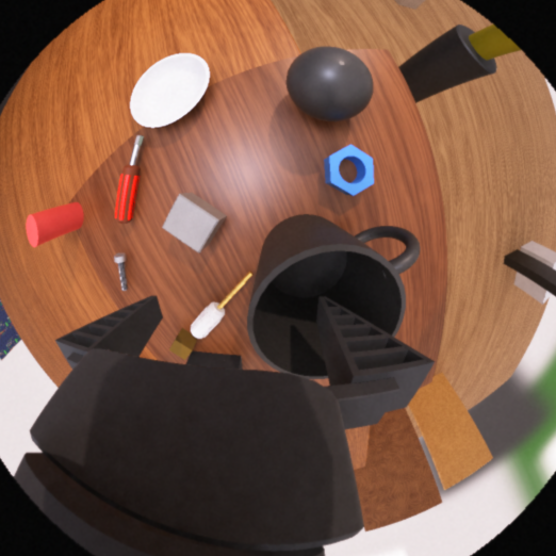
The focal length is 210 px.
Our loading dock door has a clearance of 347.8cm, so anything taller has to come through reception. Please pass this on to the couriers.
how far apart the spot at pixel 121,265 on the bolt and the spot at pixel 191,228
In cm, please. 11.6
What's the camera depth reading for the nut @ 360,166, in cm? 15.3
